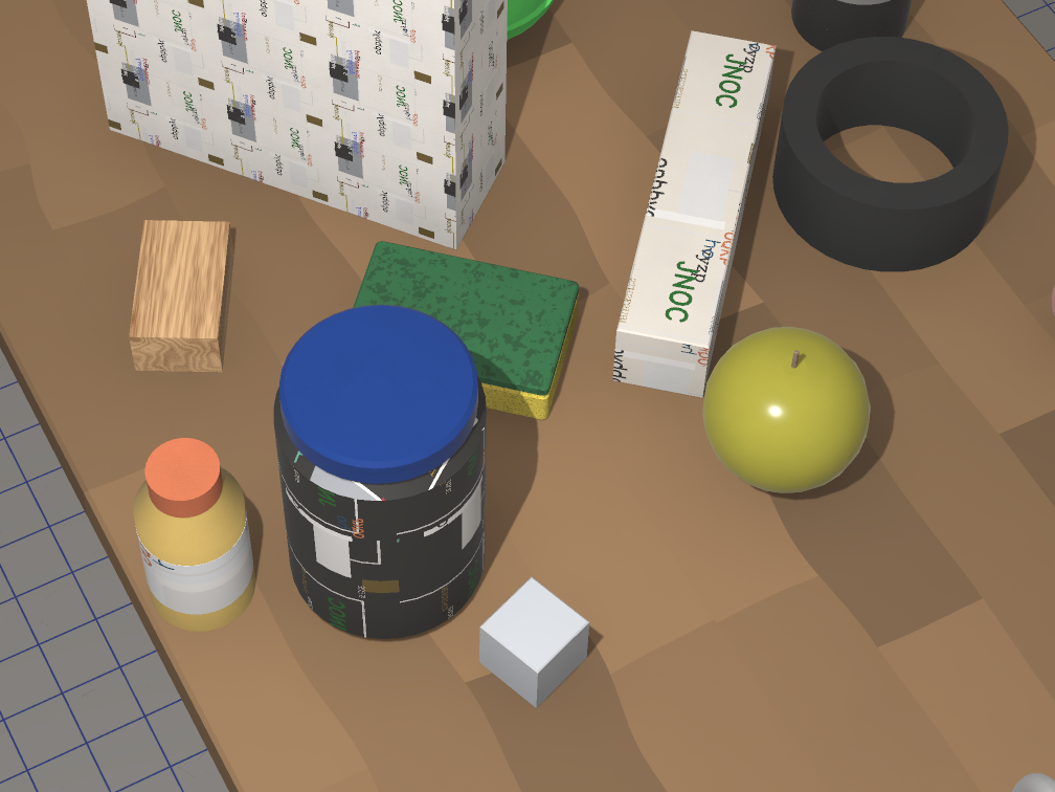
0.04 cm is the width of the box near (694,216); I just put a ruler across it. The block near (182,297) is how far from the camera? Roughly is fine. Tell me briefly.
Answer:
Around 1.15 m.
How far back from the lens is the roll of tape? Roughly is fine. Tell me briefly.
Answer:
1.24 m or so.
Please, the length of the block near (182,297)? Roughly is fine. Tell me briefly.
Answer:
About 0.07 m.
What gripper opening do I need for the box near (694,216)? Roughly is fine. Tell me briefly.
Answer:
Roughly 0.04 m. The 0.04 cm figure must have the wrong number or unit.
